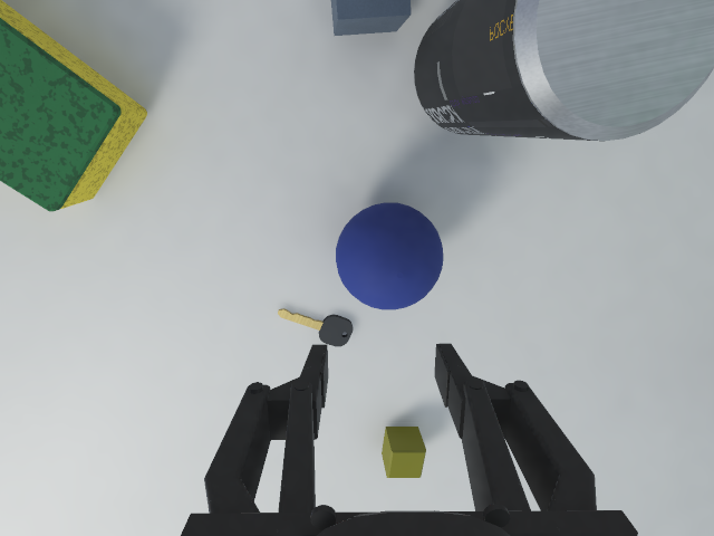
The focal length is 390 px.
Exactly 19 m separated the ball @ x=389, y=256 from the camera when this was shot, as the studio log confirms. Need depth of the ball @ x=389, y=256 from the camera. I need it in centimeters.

Roughly 19 centimeters. The 19 m figure must have the wrong number or unit.

